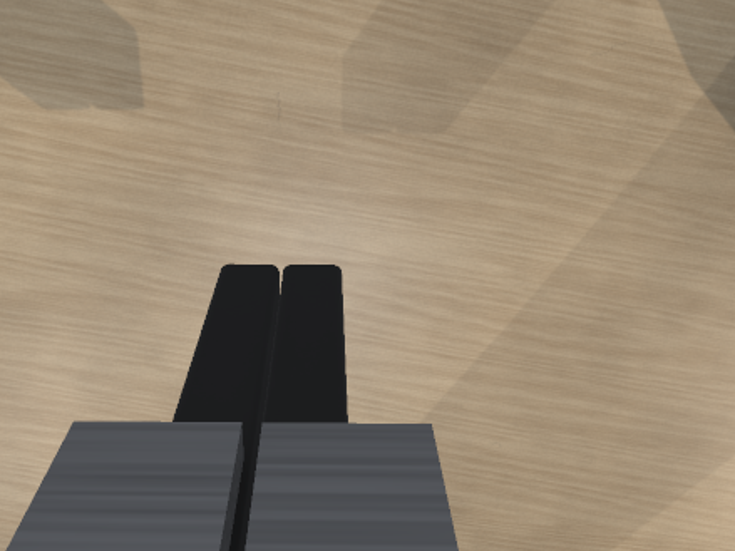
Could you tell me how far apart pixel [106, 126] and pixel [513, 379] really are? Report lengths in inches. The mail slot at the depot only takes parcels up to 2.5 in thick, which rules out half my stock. 5.6
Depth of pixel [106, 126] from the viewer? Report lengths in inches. 7.7
